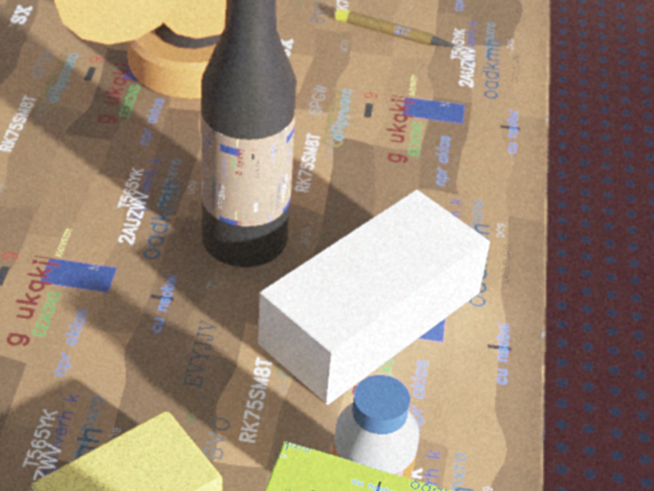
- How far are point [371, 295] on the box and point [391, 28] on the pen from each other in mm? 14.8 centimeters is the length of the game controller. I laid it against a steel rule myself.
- about 341 millimeters
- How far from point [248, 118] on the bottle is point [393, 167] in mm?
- about 201 millimeters
